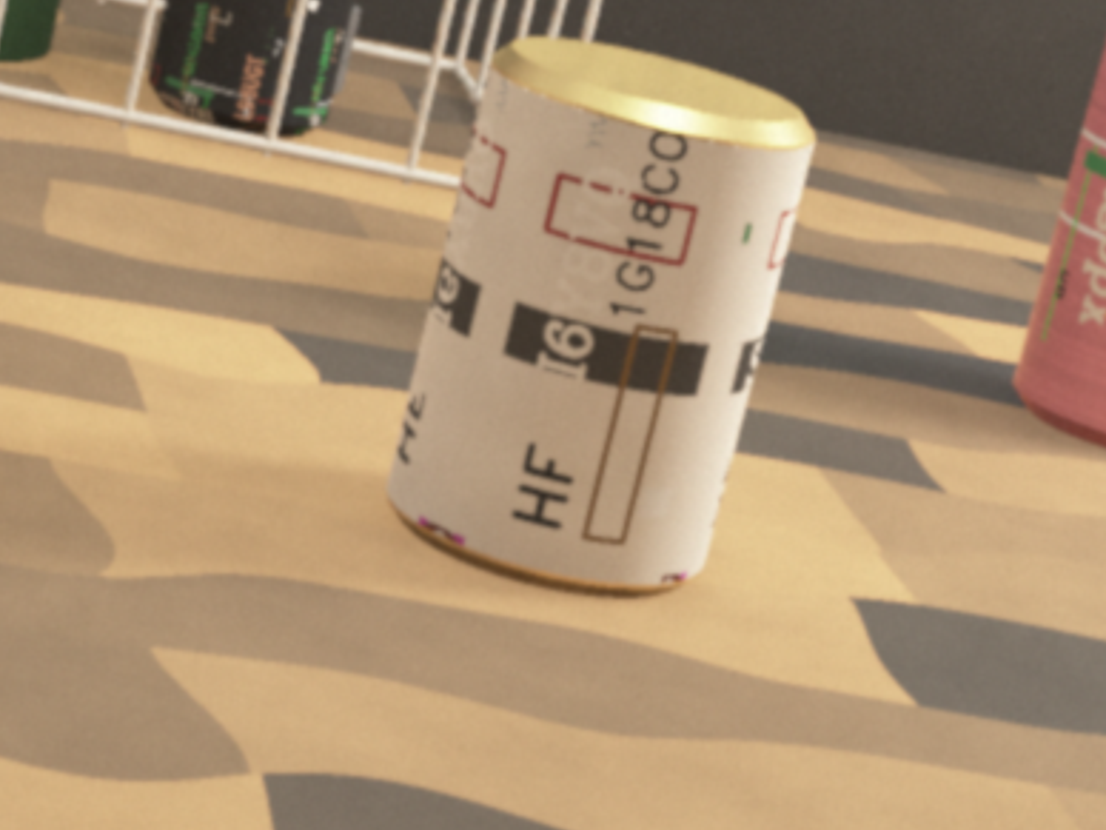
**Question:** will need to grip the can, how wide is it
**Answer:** 72 mm

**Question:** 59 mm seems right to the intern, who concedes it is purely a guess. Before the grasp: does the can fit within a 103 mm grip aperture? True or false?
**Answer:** true

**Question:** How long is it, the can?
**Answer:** 121 mm

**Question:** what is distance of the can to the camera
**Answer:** 764 mm

